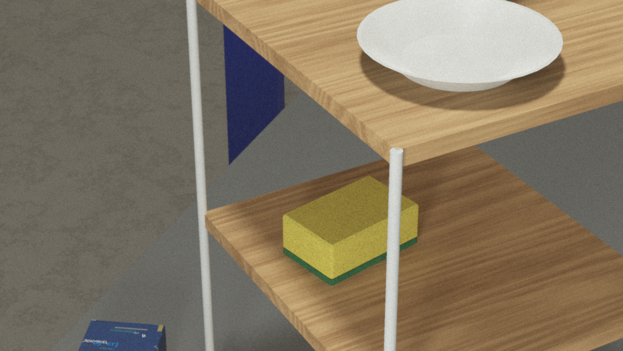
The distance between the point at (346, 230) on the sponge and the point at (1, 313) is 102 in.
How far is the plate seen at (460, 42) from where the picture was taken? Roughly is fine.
49 in
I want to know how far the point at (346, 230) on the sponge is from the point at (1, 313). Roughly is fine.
102 in
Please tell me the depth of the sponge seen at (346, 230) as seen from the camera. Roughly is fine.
56 in
